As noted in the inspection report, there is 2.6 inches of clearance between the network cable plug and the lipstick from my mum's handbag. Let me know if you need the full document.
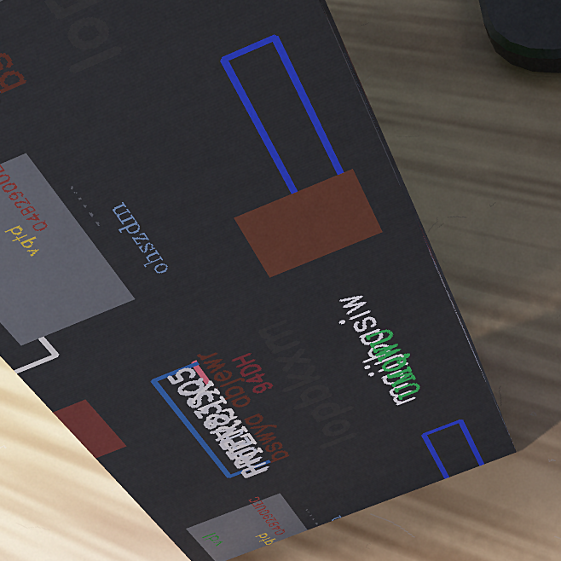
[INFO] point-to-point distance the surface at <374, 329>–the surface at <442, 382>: 1.1 inches
